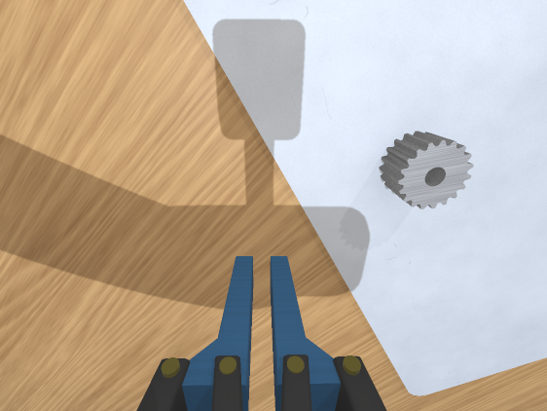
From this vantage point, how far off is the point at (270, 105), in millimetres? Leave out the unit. 130
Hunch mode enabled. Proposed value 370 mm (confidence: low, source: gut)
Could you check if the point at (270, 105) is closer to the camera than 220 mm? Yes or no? yes
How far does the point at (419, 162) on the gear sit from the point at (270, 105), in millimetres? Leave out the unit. 75
